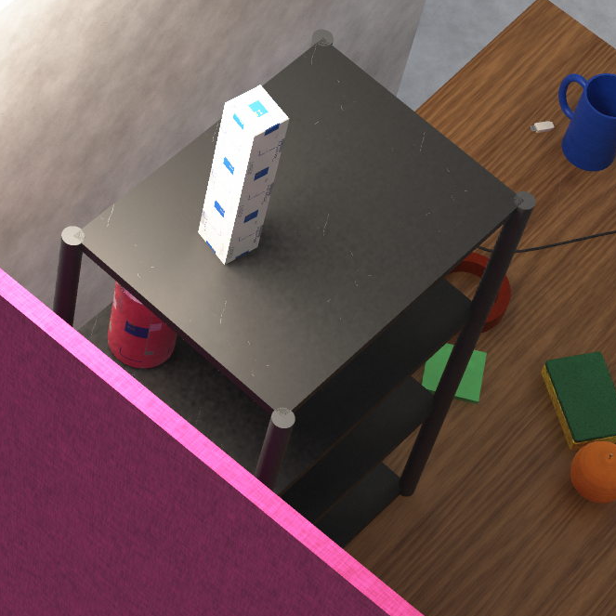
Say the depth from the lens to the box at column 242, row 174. 1.97 m
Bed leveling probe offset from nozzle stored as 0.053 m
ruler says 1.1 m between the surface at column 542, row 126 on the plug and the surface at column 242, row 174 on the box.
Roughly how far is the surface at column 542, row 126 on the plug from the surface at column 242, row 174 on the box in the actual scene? 1.1 m
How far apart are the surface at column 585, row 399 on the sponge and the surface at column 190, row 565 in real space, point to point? 0.79 m
